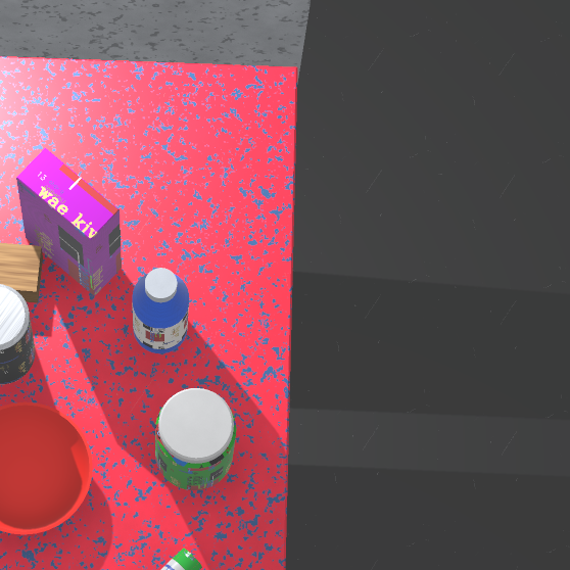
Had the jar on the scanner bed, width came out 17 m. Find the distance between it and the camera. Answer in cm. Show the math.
17 m can't be right, so I'll go by the picture.
Real size: about 7.3 cm
Endpoints: (155, 439), (234, 439)
Size in pixels = 234 - 155 = 79 px
Focal length: about 2230 px
Distance from the camera = focal length * real size / size in pixels = 2230 * 7.3 / 79 = 206.1 cm
